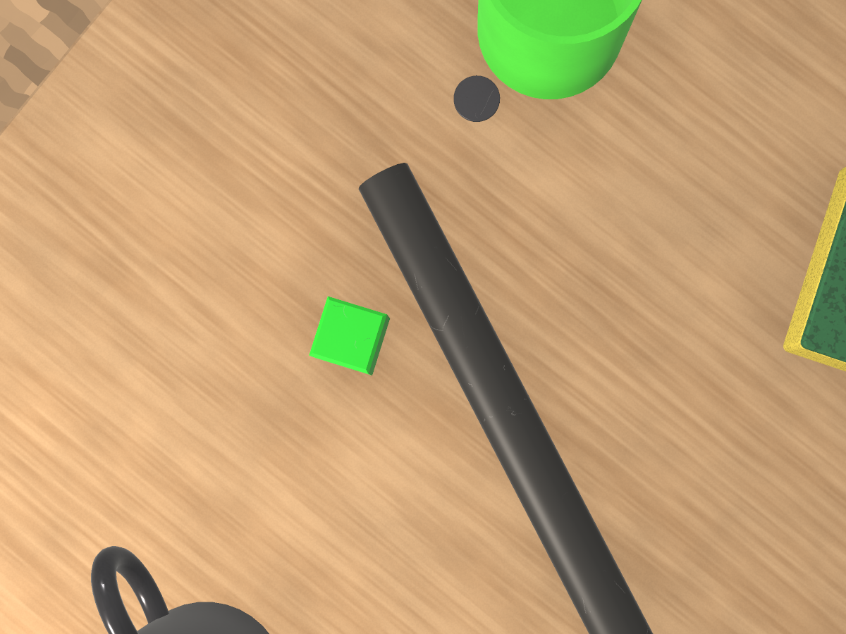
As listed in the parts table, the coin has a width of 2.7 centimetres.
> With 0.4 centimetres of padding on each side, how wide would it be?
3.5 centimetres
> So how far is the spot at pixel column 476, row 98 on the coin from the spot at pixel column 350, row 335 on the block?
16.2 centimetres
